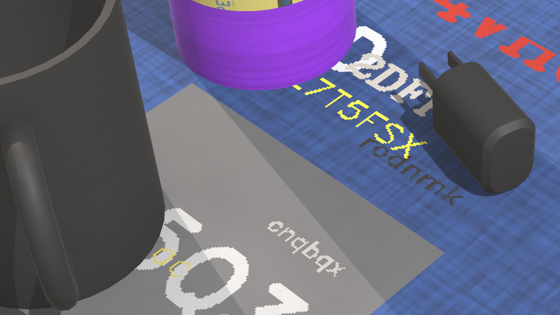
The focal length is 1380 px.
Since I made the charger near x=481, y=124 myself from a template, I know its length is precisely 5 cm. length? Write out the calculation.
Actual size ~ 5.0 cm (your figure)
So the length is 5.0 cm.
